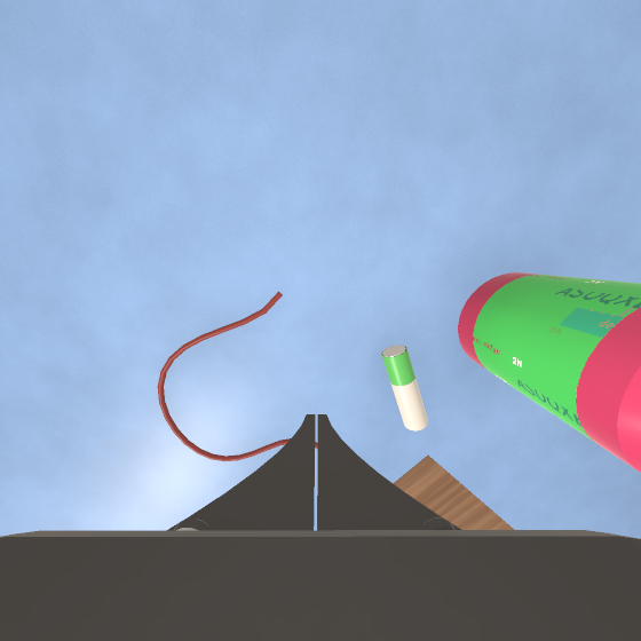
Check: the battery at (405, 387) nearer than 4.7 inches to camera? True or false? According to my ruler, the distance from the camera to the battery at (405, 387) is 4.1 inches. true
